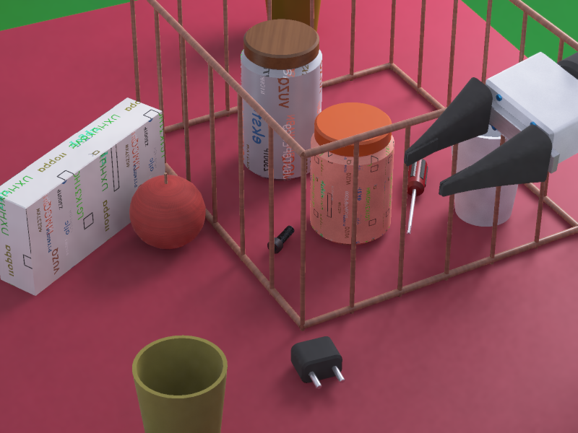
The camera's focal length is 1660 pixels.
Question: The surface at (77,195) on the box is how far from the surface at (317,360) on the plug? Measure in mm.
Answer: 253mm

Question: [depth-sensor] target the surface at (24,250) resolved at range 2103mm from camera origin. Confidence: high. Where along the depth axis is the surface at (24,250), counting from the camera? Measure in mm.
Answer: 2103mm

